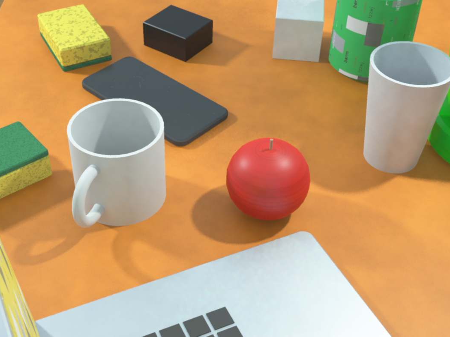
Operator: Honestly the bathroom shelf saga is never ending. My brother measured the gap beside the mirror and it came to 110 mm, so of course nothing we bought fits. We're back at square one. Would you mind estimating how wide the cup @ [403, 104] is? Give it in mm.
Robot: That'd be about 65 mm.
